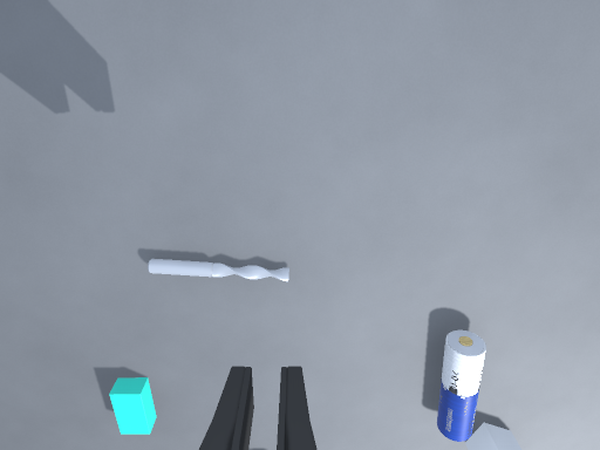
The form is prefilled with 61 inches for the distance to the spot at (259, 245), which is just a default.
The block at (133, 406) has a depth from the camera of 8.7 inches.
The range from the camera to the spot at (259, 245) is 7.5 inches.
